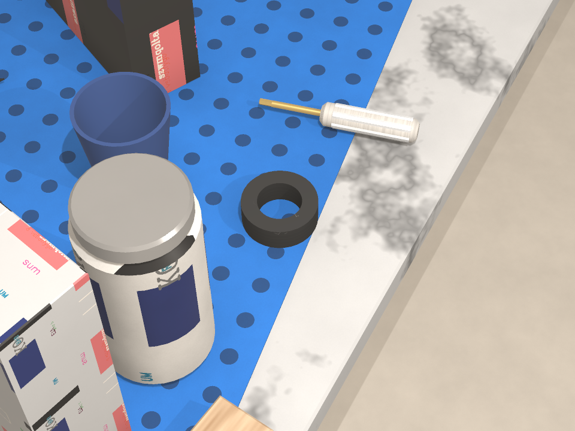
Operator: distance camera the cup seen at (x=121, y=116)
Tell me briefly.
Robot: About 79.3 cm from the camera.
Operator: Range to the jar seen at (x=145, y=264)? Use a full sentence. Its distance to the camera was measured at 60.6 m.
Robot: It looks closer to 60.6 cm, so I'd double-check that 60.6 m.
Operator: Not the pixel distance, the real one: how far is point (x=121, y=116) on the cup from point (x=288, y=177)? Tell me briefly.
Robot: That's roughly 12.8 cm.
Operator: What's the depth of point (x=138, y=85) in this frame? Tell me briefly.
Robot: Maybe 77.2 cm.
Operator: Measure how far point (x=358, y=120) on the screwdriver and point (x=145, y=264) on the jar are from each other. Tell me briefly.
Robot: They're about 27.3 cm apart.
